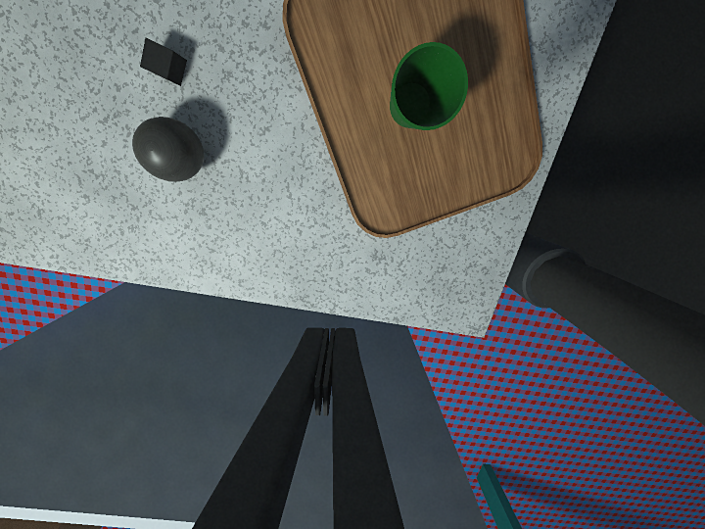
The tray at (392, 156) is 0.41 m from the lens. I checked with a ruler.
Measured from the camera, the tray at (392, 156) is 0.41 m away.
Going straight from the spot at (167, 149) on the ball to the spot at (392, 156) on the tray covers 0.28 m.
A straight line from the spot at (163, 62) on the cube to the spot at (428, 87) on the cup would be 0.32 m long.
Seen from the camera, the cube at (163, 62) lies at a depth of 0.34 m.
